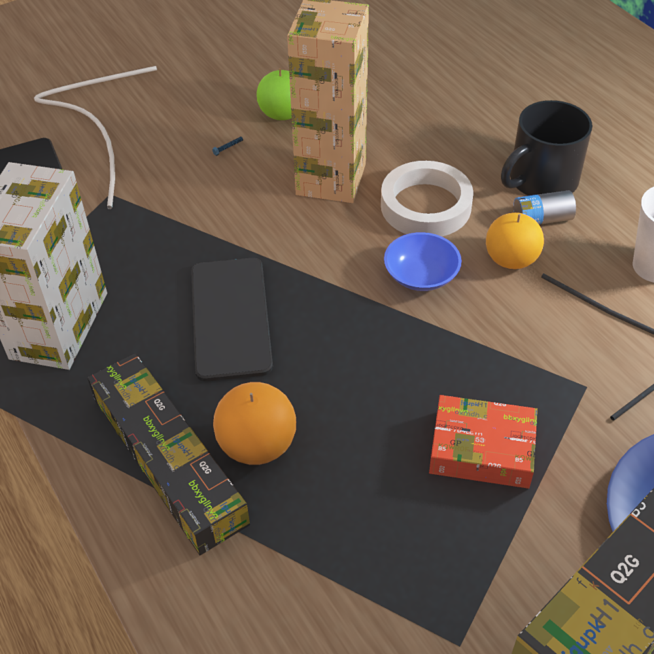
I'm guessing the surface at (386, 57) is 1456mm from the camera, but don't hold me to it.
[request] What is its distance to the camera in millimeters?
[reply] 1306mm
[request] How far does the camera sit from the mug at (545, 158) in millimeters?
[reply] 1078mm
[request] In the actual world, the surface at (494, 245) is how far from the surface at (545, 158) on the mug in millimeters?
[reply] 132mm
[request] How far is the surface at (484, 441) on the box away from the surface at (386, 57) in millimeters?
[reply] 635mm
